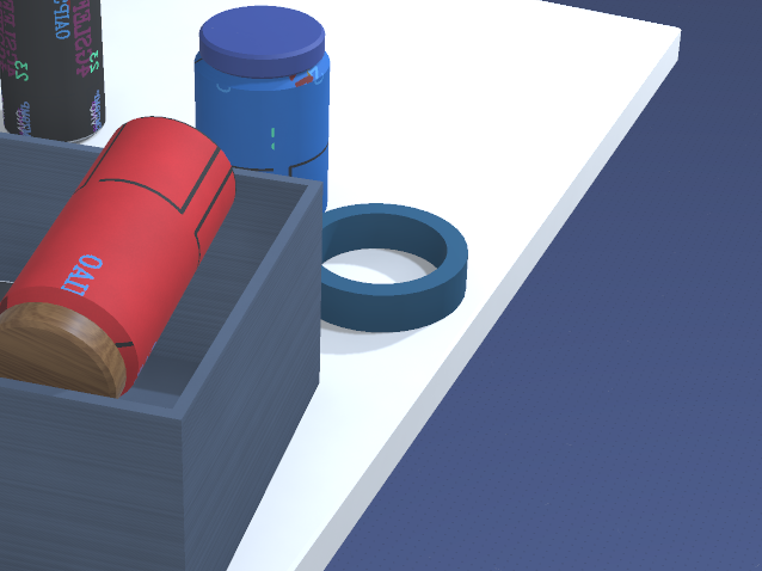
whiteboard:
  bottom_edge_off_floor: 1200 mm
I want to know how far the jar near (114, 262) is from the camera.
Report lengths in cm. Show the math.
Physical size ~ 6.3 cm
Edge pixels: (50, 229), (178, 299)
Apparent size = sqrt((178 - 50)**2 + (299 - 229)**2) = 146 px
Focal length ~ 1780 px
Distance from the camera = focal length * physical size / apparent size = 1780 * 6.3 / 146 = 76.8 cm
